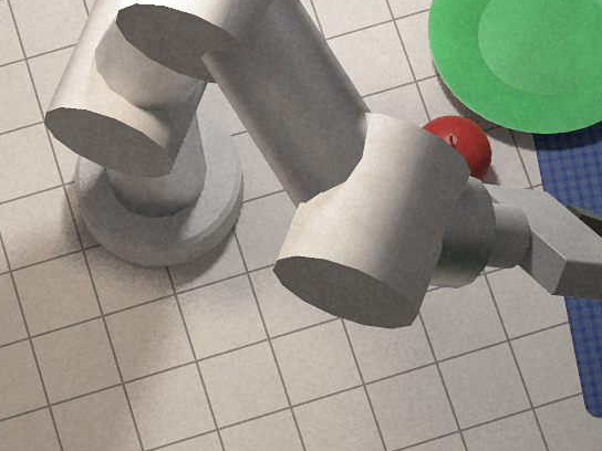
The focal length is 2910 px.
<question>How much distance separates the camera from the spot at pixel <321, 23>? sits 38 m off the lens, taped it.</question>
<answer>Roughly 2.27 m. The 38 m figure must have the wrong number or unit.</answer>
